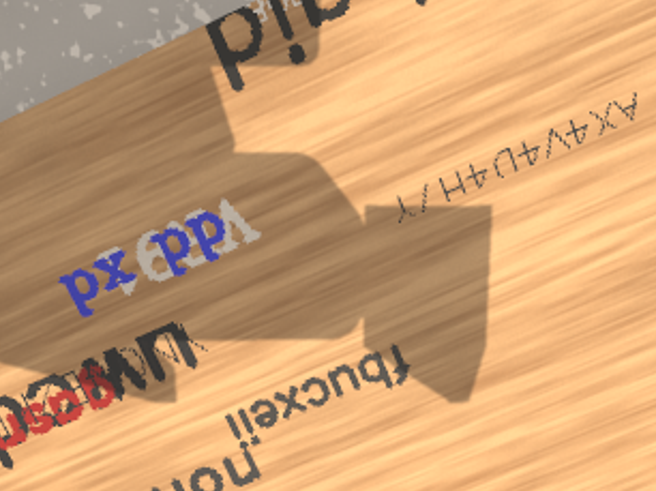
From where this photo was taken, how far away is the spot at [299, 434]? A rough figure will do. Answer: It's 0.18 m away.
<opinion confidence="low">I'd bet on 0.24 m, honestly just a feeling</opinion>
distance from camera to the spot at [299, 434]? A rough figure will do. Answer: Around 0.18 m.
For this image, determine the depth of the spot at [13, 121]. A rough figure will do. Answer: The spot at [13, 121] sits about 0.18 m away.
